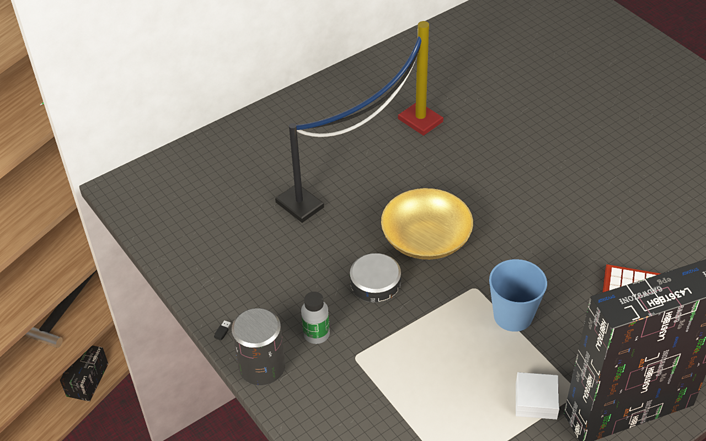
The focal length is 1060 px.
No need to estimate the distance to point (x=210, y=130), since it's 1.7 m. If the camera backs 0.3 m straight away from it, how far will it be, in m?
2 m

